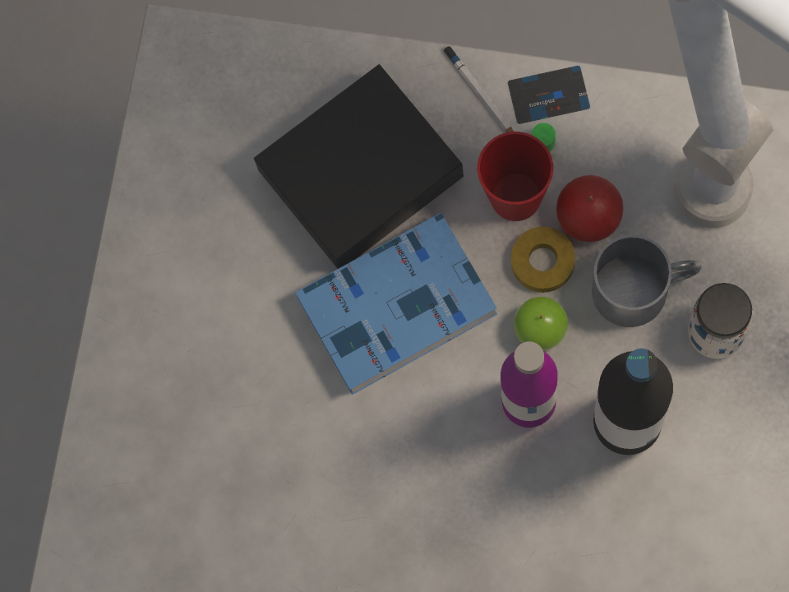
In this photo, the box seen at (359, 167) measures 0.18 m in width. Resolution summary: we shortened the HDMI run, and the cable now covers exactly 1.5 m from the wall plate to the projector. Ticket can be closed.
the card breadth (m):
0.05
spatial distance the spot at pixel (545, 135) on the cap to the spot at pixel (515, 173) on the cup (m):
0.06
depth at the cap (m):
2.41
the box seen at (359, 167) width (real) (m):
0.18
